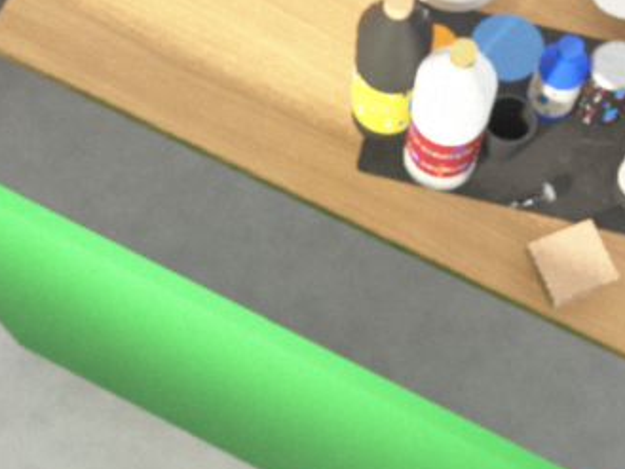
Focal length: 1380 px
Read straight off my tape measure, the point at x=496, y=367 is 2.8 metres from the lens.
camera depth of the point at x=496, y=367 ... 2.8 metres.
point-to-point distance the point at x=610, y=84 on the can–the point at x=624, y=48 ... 0.06 metres.
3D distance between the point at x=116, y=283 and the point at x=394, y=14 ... 0.47 metres.
